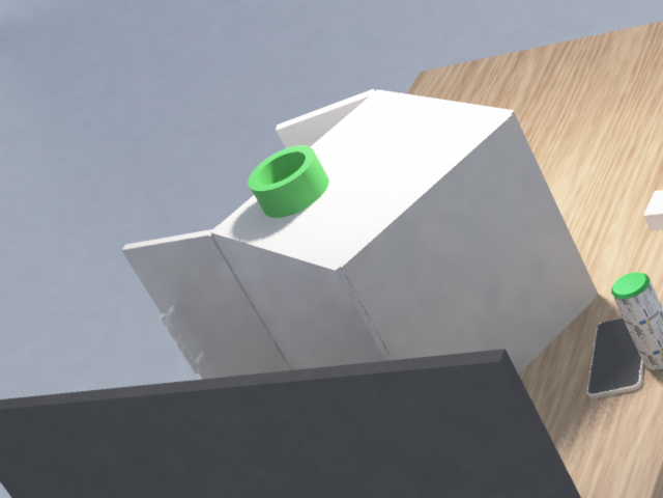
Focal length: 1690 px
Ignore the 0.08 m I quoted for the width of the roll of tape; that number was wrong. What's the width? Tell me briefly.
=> The roll of tape measures 0.1 m across.
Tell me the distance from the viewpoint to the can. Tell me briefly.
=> The range from the camera to the can is 2.2 m.
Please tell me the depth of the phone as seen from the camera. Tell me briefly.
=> In camera coordinates, the phone has a depth of 2.3 m.
